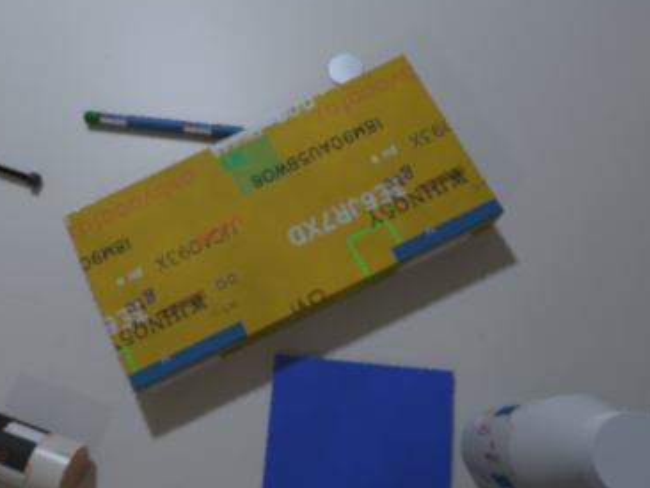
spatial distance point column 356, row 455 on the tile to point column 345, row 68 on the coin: 24.4 cm
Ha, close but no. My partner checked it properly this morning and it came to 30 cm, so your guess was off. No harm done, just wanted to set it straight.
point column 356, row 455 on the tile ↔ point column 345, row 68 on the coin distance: 30 cm
